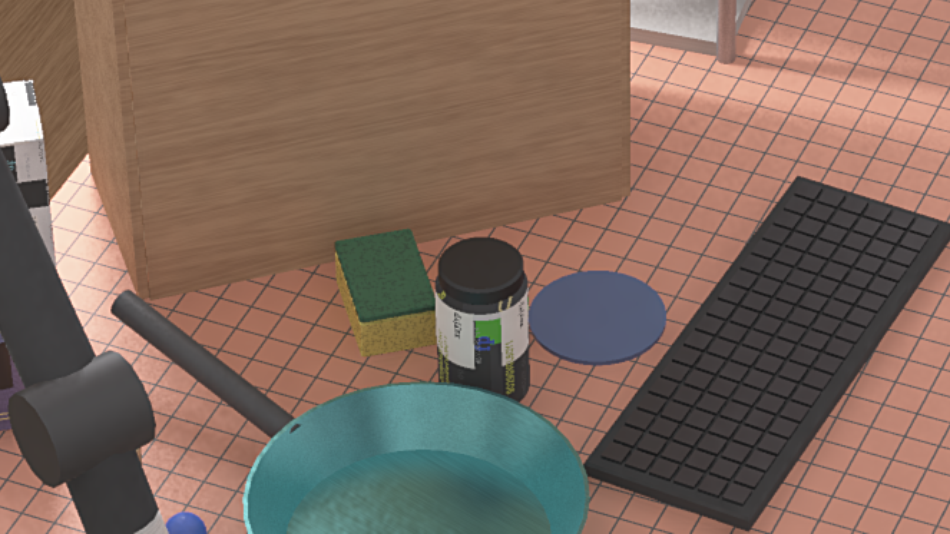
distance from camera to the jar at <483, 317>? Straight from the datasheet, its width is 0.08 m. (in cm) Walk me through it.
Real span = 8.0 cm, as given
Edge pixels: (437, 320), (528, 318)
Apparent span = √((528 − 437)² + (320 − 318)²) = 91 px
Focal length ≈ 4710 px
Distance from the camera = focal length × real span / apparent span = 4710 × 8.0 / 91 = 414.1 cm
